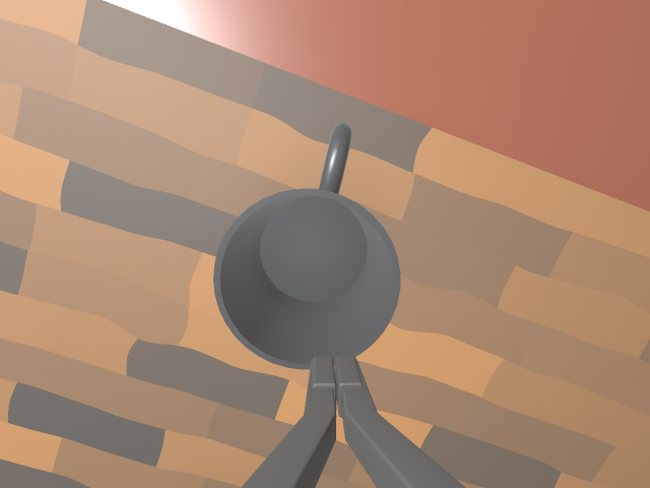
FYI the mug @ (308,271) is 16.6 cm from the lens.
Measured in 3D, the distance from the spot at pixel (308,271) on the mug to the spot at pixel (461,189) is 9.7 cm.
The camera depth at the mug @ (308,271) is 16.6 cm.
